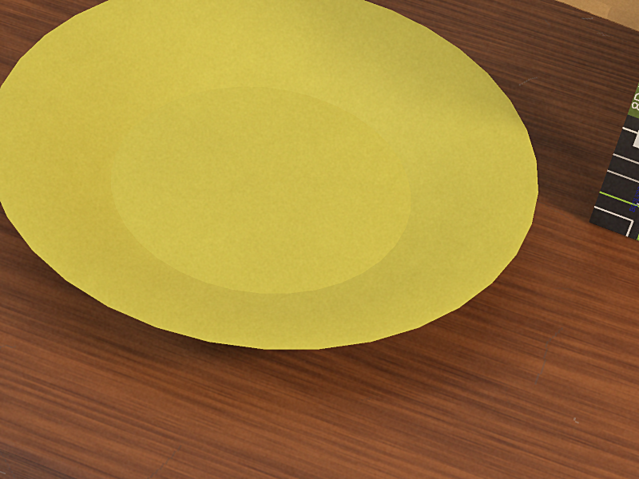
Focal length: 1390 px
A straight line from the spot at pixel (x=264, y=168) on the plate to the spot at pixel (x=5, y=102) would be 0.084 m long.
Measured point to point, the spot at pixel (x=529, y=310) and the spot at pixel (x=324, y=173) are 0.08 m apart.
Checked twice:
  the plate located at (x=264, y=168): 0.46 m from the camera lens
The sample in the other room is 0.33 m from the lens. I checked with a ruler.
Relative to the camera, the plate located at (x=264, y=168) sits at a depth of 0.46 m.
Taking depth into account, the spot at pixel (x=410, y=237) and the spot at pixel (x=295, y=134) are 0.059 m apart.
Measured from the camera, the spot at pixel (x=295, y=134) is 0.474 m away.
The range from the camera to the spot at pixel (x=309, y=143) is 0.471 m.
